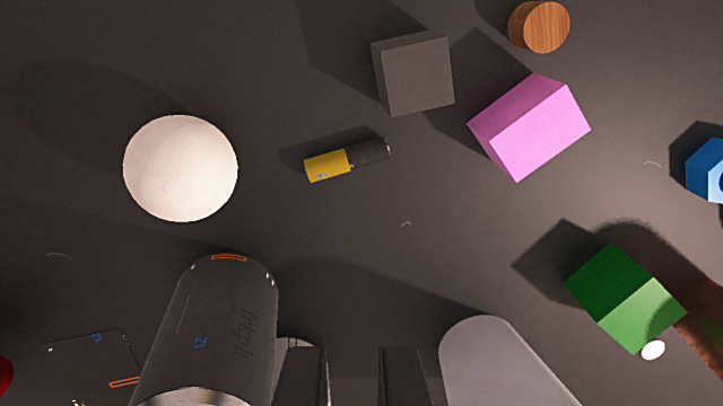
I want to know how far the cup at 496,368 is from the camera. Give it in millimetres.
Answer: 299
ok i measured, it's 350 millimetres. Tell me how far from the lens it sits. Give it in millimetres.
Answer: 350
